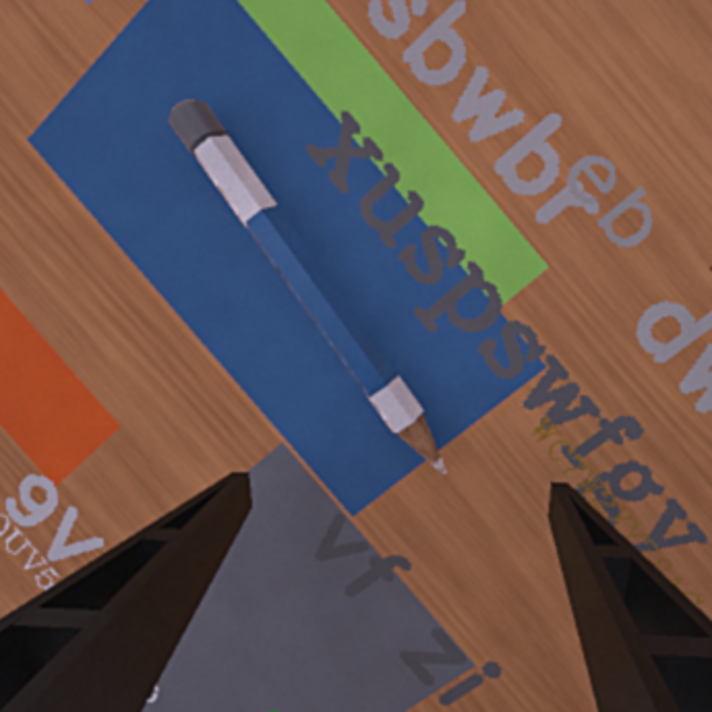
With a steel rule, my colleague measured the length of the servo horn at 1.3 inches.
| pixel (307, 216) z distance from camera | 4 inches |
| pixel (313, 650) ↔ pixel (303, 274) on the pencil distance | 4 inches |
